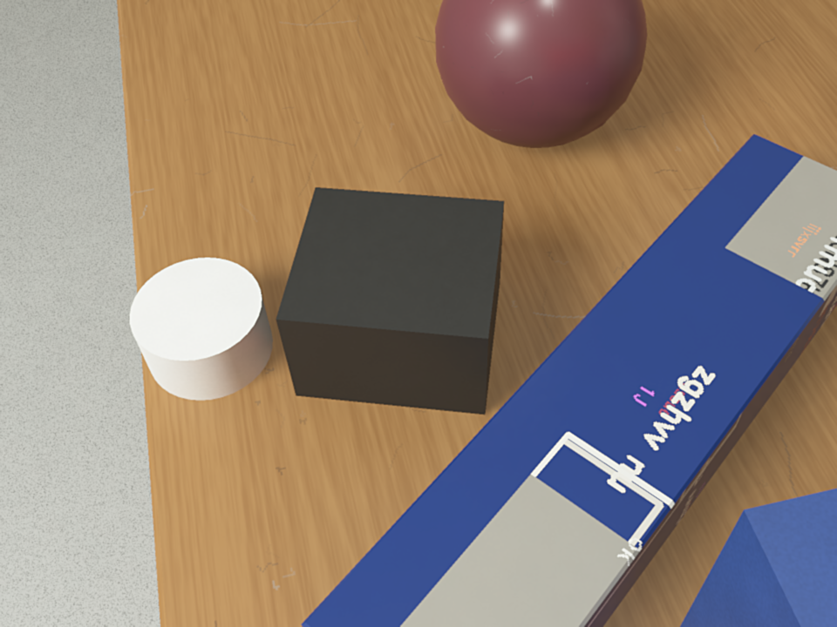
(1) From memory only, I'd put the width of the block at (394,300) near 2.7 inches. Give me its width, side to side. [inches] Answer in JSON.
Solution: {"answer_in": 2.3}
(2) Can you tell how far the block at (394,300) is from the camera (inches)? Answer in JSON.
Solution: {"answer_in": 9.8}
